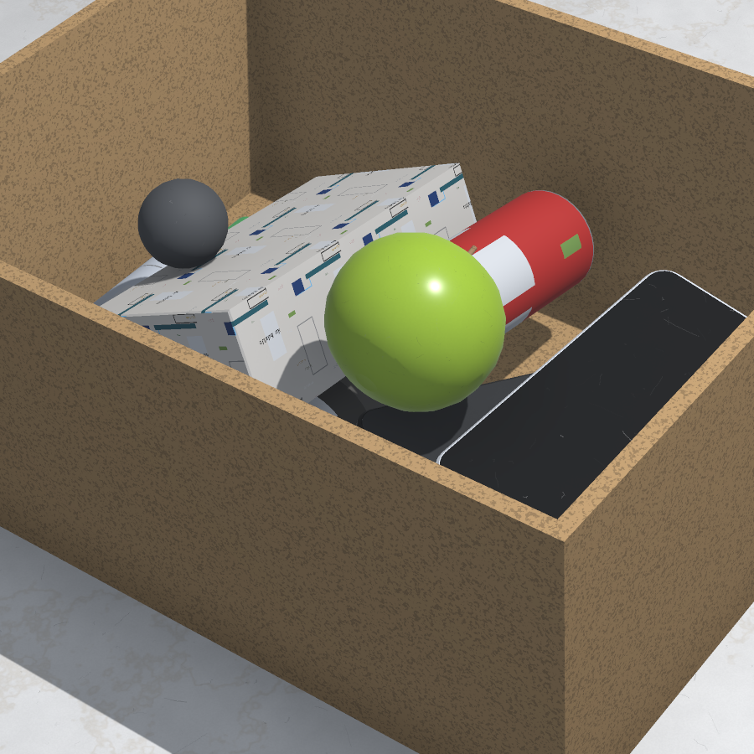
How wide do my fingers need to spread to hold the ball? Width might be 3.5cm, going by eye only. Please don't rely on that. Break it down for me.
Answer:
Distance from the camera ≈ 103.4 cm
Edges: (138, 223), (227, 223)
Apparent size = 227 - 138 = 89 px
Focal length ≈ 2200 px
Actual size = distance from the camera * apparent size / focal length = 103.4 * 89 / 2200 = 4.2 cm
